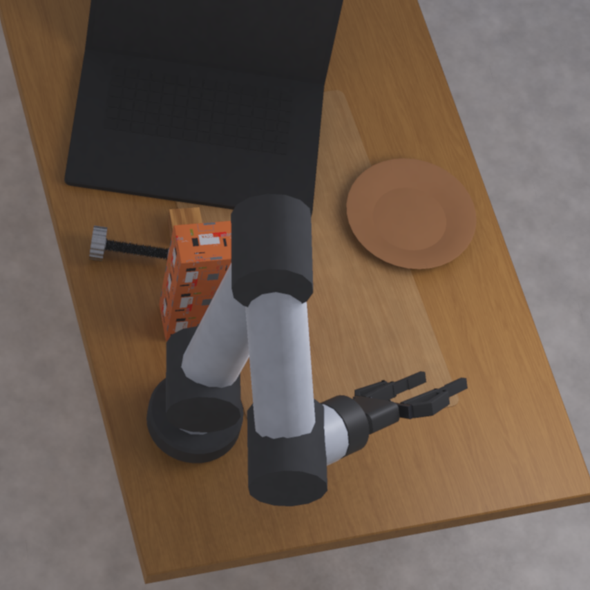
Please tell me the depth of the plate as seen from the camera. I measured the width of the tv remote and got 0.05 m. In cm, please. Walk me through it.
Physical size ~ 18.5 cm
Edge pixels: (347, 213), (475, 213)
Size in pixels = 475 - 347 = 128 px
Focal length ~ 2450 px
Depth = focal length * physical size / size in pixels = 2450 * 18.5 / 128 = 354.1 cm
